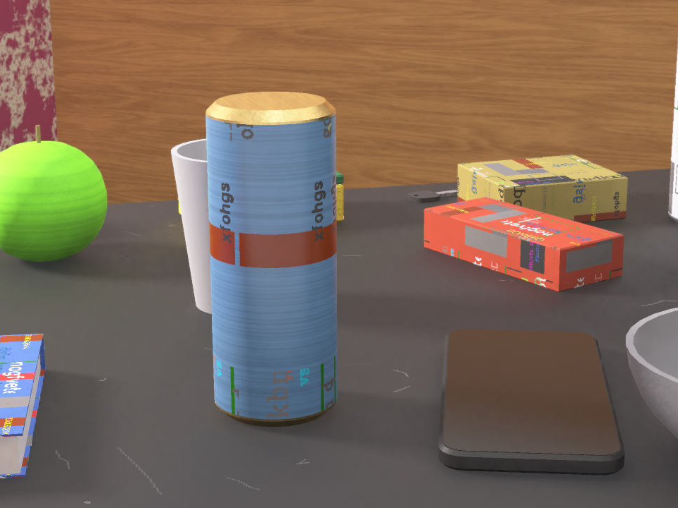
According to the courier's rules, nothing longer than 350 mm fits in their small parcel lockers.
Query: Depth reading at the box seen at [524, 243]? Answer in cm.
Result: 79.8 cm
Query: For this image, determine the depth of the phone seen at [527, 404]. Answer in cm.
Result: 60.6 cm
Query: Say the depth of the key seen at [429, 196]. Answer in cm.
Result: 98.3 cm
